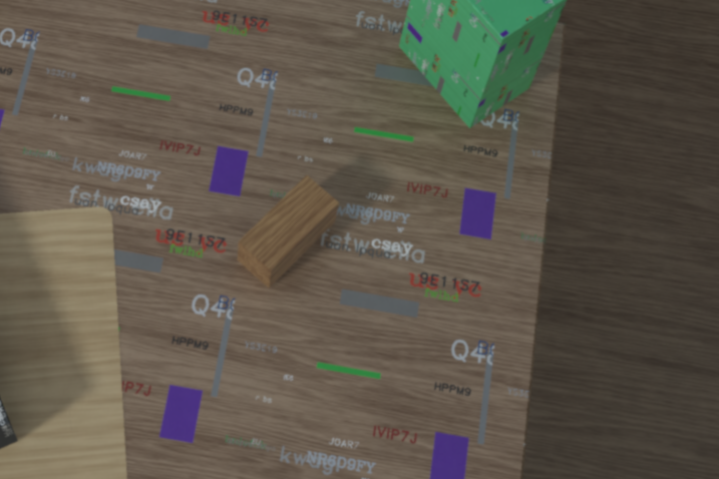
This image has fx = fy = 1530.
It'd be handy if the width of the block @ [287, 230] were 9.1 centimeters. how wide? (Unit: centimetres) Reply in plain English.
The true width of the block @ [287, 230] is 4.2 centimeters.
